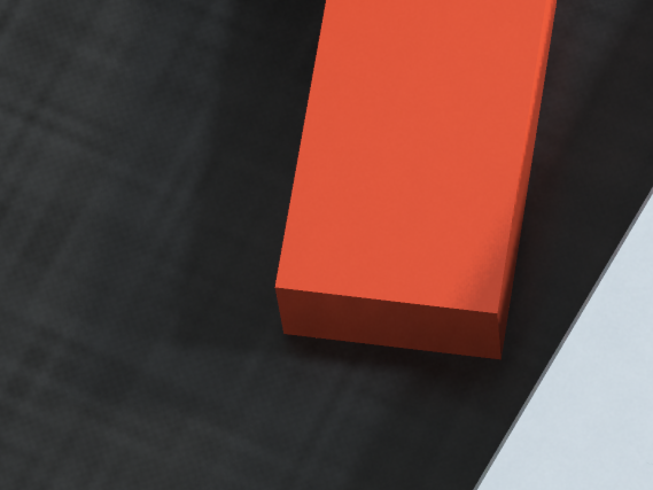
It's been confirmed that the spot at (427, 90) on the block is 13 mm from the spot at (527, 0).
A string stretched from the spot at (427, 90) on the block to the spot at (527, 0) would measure 13 mm.
